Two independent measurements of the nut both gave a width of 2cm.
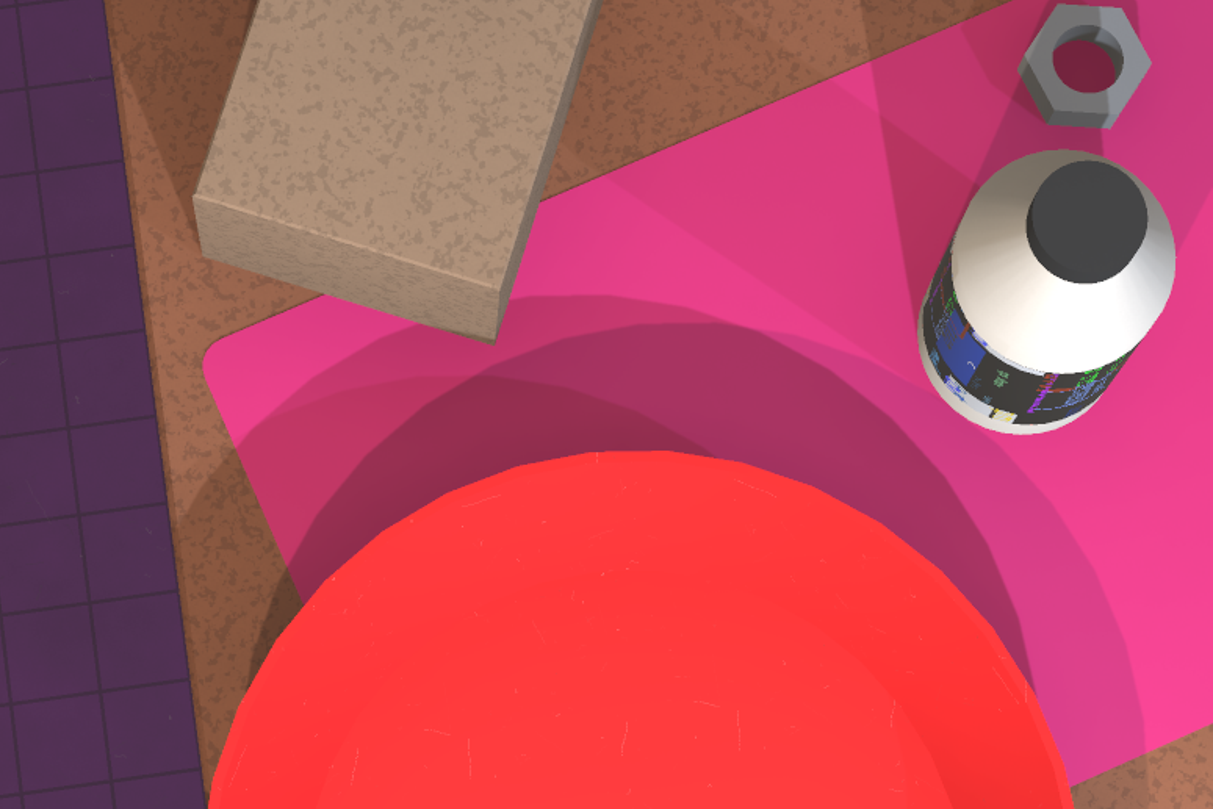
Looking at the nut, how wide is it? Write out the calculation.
True span = 2.0 cm (from the question)
No estimate is needed, so the answer is 2.0 cm.
